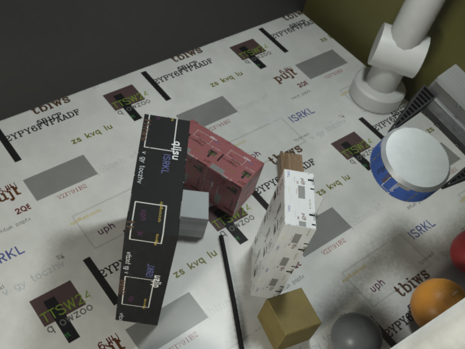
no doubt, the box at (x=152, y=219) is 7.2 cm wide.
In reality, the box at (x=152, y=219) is 7.2 cm wide.
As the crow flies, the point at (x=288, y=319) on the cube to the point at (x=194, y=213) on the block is 25.8 cm.
